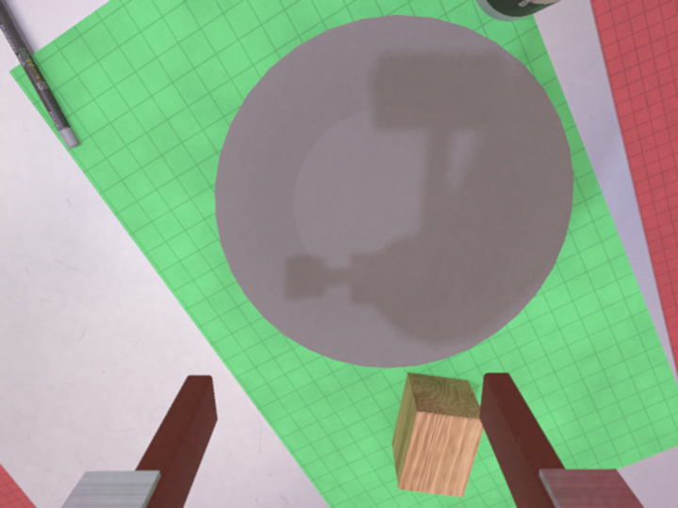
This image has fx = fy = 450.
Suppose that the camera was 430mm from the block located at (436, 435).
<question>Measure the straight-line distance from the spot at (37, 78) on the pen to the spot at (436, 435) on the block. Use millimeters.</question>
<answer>479mm</answer>
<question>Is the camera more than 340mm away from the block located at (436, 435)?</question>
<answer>yes</answer>
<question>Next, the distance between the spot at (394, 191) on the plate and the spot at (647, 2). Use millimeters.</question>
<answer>1540mm</answer>
